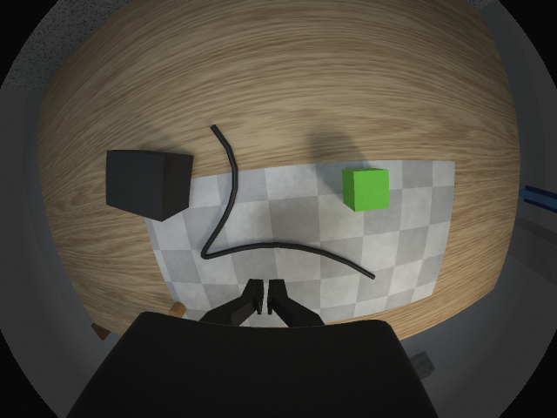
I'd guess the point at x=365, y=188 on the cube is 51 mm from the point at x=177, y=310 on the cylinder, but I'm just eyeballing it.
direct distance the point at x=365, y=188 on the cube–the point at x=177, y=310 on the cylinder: 306 mm
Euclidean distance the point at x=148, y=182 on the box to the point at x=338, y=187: 195 mm
